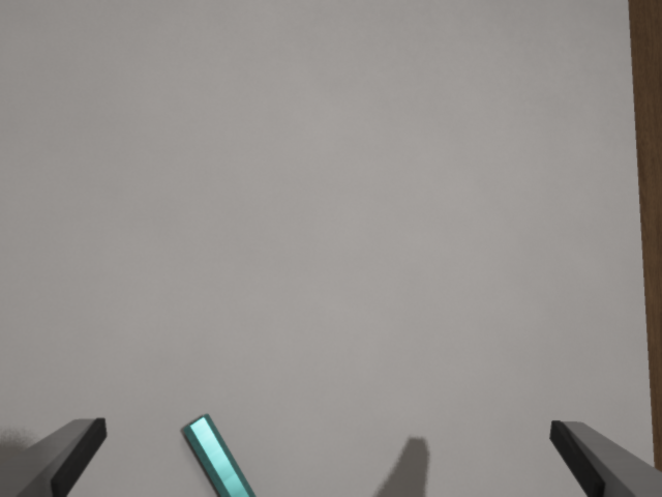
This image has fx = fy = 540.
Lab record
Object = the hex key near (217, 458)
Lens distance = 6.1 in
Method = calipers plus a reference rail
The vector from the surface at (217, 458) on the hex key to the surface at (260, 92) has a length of 5.1 in.
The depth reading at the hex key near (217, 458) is 6.1 in.
